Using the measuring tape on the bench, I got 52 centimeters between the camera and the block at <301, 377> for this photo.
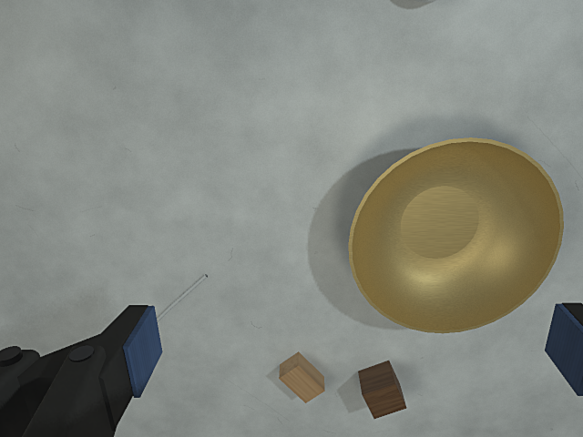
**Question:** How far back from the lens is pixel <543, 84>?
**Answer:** 41.1 centimeters

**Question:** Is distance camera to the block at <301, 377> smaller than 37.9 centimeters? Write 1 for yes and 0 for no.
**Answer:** 0

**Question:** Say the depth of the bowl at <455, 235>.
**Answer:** 46.8 centimeters

